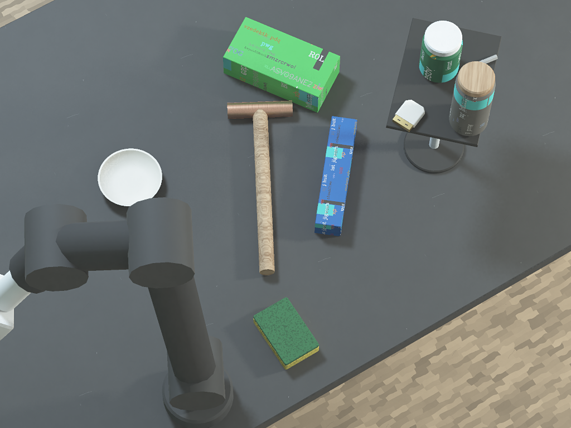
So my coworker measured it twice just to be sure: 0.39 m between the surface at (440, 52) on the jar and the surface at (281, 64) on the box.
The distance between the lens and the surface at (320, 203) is 3.25 m.
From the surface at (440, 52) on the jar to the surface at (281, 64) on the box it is 0.39 m.
